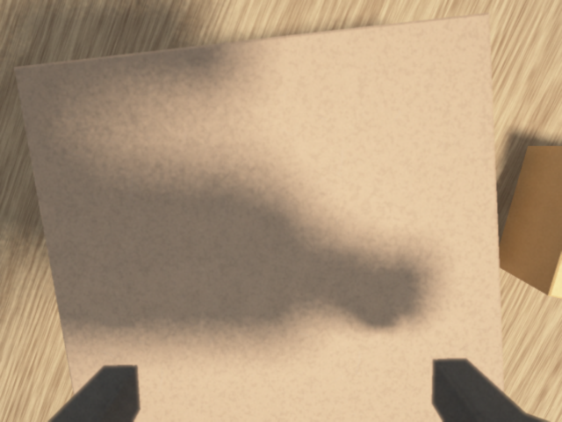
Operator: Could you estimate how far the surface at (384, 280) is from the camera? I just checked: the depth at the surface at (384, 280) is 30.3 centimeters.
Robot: 30.3 centimeters
